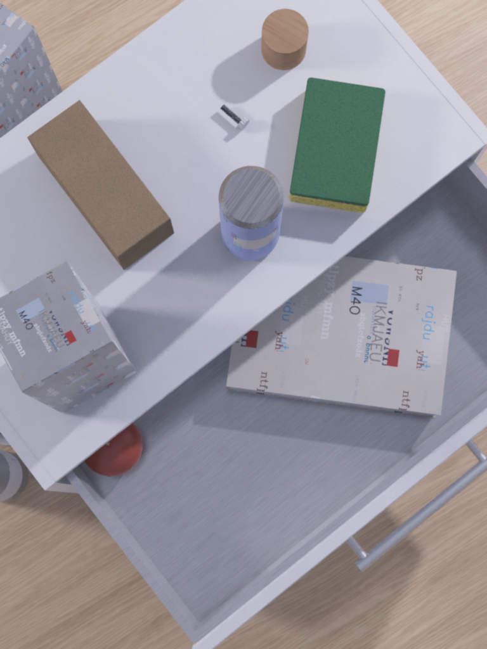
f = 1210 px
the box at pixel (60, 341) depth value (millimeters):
889
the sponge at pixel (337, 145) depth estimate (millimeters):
1090
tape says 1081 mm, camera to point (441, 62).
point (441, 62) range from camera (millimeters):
1081
